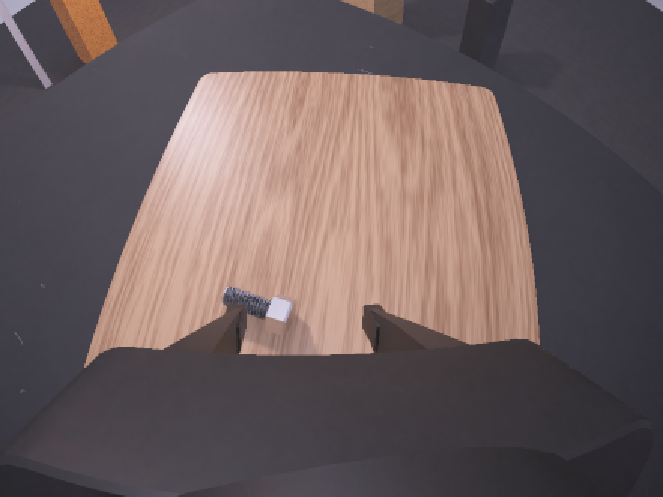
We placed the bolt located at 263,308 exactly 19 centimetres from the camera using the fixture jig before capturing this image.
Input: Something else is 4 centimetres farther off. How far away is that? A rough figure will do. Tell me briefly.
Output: Going by the figure you gave, it's 23 centimetres.
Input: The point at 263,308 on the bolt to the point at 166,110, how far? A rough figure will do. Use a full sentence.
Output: The segment joining the point at 263,308 on the bolt and the point at 166,110 has a length of 21 centimetres.
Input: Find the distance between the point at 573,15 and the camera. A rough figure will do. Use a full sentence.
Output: The point at 573,15 has a depth from the camera of 175 centimetres.
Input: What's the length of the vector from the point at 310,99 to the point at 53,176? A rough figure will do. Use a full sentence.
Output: A straight line from the point at 310,99 to the point at 53,176 would be 23 centimetres long.
